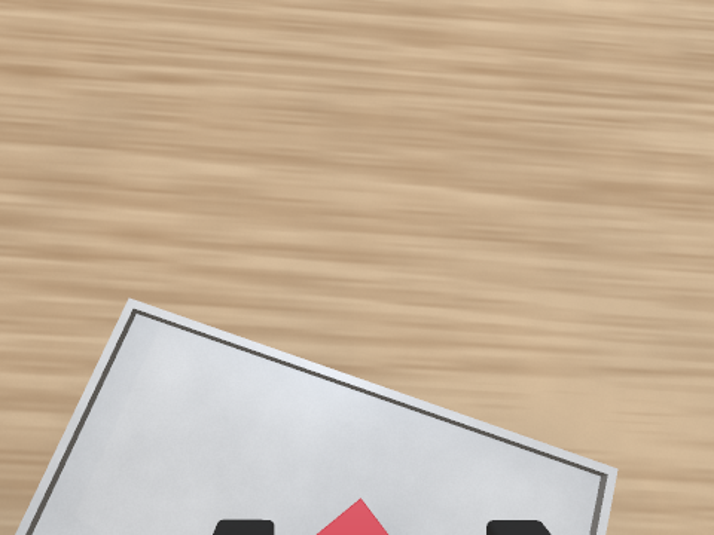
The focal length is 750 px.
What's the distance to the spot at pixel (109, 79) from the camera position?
Around 35.9 cm.
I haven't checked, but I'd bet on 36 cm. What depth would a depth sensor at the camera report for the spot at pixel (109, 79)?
The depth is 35.9 cm.
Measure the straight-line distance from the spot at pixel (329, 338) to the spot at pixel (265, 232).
It comes to 5.7 cm.
